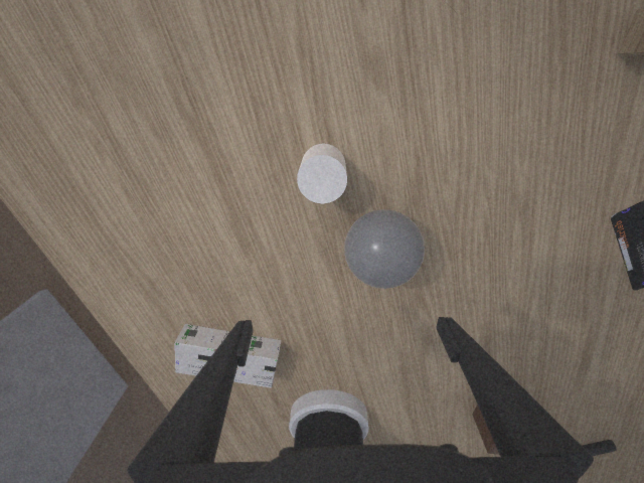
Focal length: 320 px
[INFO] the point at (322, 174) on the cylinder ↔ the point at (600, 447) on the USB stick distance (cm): 47.1
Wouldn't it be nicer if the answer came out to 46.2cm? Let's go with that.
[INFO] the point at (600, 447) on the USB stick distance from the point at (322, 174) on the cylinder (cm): 47.1
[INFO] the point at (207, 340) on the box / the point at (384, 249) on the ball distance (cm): 19.7
